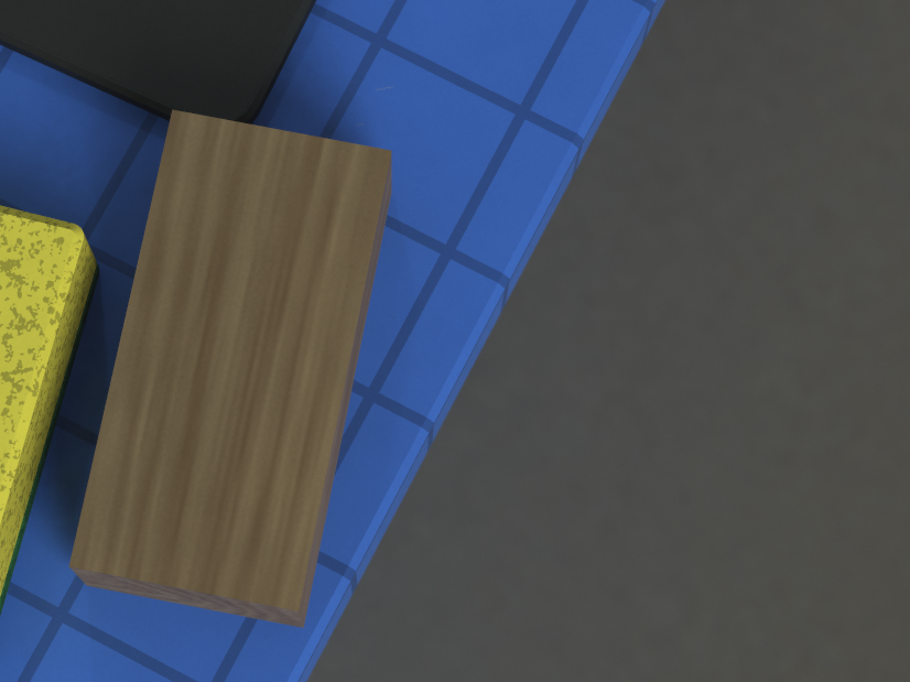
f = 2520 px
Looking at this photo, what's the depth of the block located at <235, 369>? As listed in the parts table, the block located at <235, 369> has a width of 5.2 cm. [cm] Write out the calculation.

True span ≈ 5.2 cm (given)
Edge pixels: (119, 343), (350, 390)
Span in pixels = √((350 - 119)² + (390 - 343)²) = 236 px
Depth = focal length · true span / span in pixels = 2520 · 5.2 / 236 = 55.5 cm
